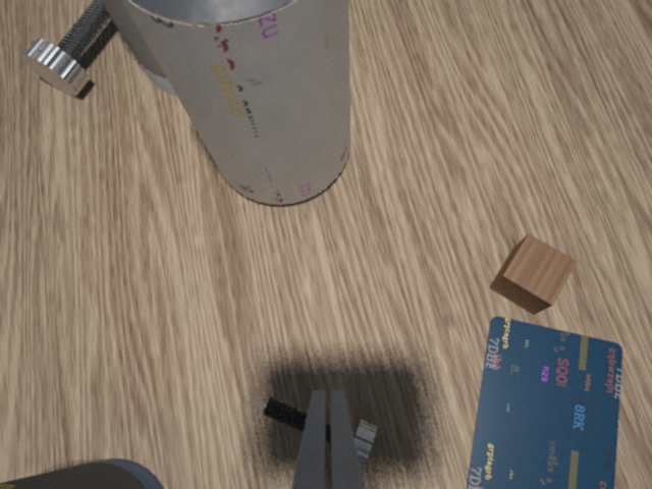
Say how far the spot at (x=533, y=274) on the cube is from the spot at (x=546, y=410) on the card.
roughly 5.5 cm
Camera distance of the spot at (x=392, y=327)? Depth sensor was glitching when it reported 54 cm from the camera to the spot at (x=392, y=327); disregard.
roughly 21 cm
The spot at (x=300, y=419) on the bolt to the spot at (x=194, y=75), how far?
roughly 12.9 cm
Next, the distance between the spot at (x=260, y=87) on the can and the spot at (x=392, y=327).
roughly 11.6 cm
